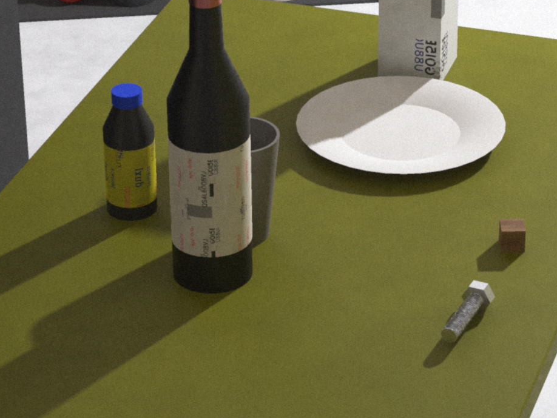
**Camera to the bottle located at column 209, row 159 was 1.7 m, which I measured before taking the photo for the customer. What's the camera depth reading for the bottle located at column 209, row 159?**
1.7 m

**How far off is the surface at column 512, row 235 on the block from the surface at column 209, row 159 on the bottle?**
0.25 m

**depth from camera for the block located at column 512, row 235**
1.8 m

